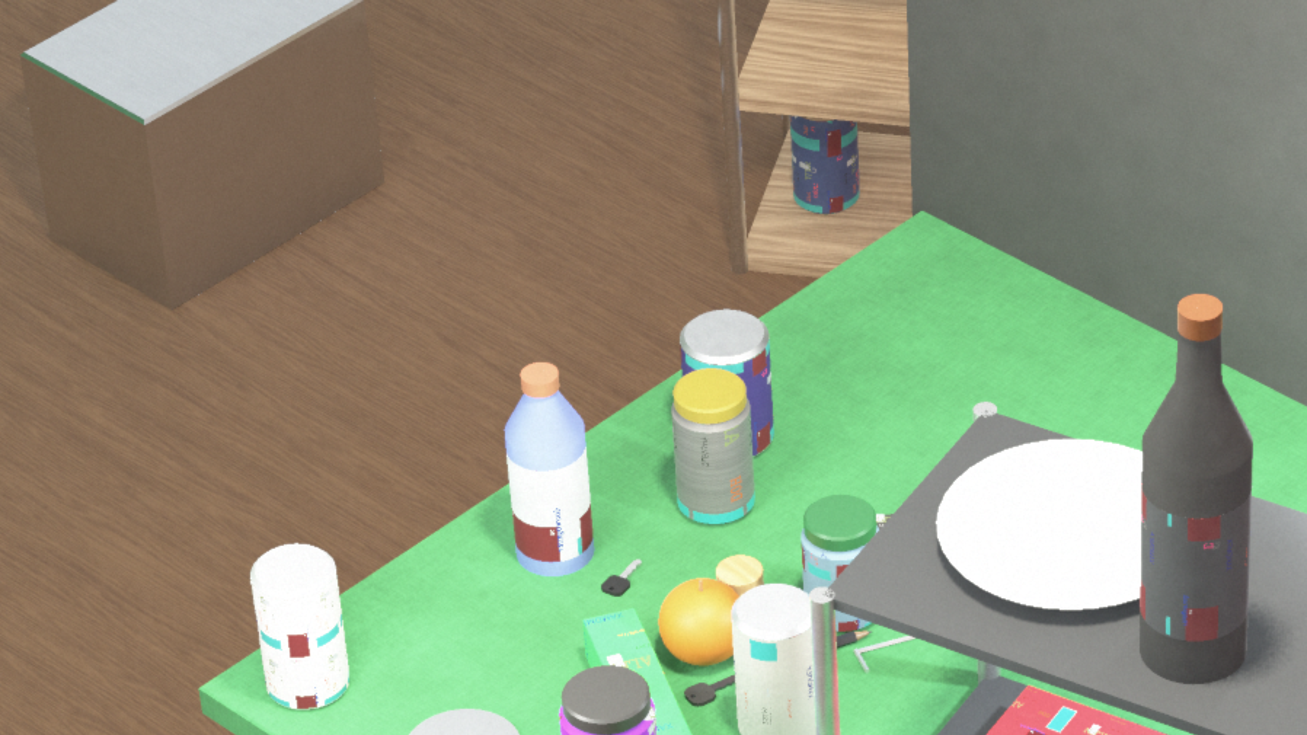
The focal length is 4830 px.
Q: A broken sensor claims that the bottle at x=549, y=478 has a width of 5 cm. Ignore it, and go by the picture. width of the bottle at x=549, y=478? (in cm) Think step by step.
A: Depth ≈ 386.7 cm
Endpoints: (508, 472), (588, 466)
Size in the image = √((588 - 508)² + (472 - 466)²) = 80 px
Actual size = depth × size in the image / focal length = 386.7 × 80 / 4830 = 6.4 cm
